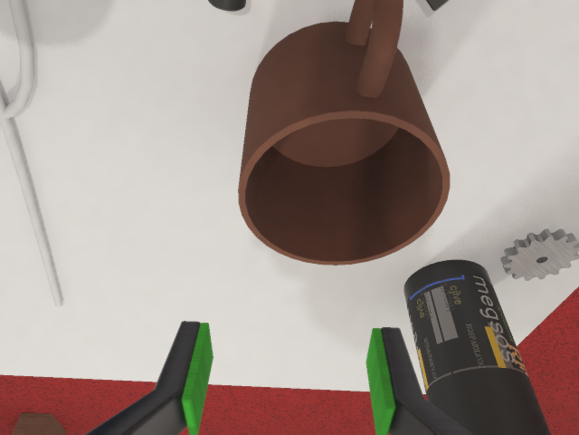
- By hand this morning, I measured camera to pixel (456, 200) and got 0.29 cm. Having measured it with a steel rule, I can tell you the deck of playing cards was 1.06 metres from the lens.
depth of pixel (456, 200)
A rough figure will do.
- Roughly 0.29 metres. The 0.29 cm figure must have the wrong number or unit.
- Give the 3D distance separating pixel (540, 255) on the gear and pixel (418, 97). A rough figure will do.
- Straight line: 0.21 metres.
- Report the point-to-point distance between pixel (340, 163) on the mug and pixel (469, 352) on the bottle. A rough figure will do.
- Around 0.15 metres.
